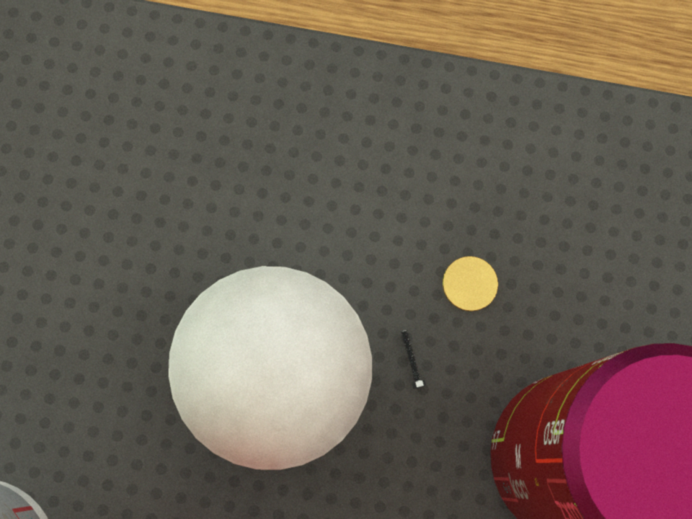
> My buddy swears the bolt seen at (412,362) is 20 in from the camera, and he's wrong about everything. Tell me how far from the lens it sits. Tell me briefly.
Looks like 18.3 in.
